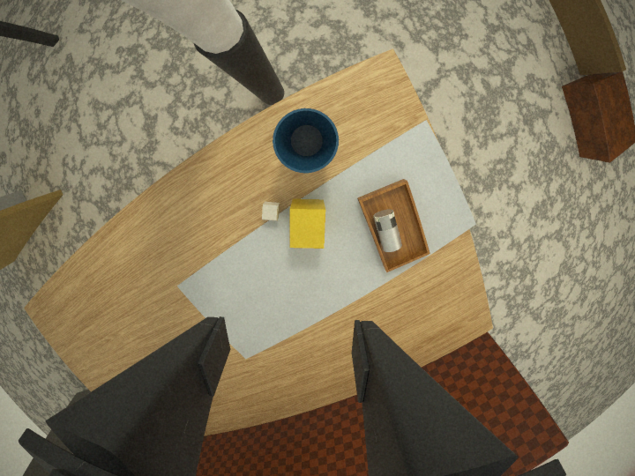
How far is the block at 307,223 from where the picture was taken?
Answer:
0.398 meters
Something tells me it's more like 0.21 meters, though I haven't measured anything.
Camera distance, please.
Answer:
0.398 meters
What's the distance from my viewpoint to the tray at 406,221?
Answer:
0.469 meters
